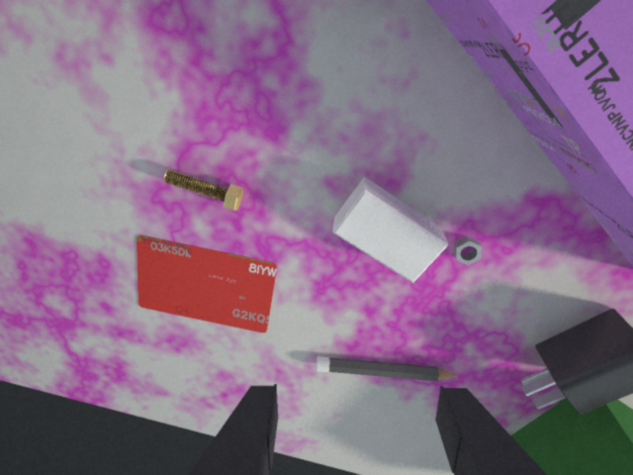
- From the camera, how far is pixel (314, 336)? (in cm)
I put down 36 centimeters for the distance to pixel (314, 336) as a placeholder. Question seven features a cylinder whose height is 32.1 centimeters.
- 26.1 centimeters or so.
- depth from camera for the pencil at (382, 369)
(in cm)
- Maybe 25.7 centimeters.
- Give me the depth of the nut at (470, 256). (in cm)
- 22.2 centimeters from the camera.
